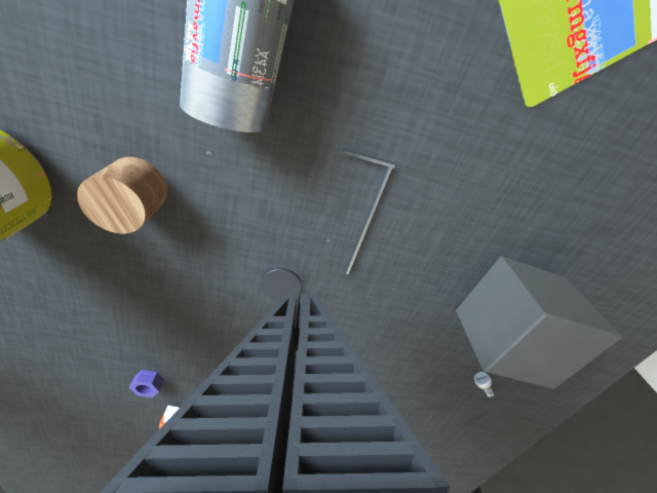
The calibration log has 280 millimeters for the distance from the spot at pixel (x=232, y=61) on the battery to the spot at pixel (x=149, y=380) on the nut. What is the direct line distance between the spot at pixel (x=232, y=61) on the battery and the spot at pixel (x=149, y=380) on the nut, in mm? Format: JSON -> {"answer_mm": 280}
